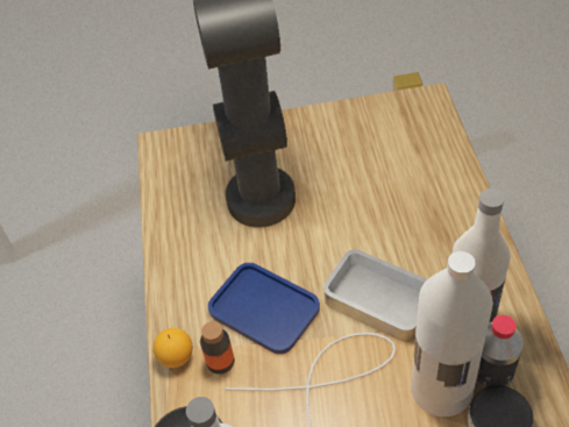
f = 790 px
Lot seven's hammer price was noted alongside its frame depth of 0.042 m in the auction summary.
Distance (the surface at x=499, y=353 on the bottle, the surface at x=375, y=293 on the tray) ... 0.25 m.
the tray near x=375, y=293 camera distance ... 1.265 m.
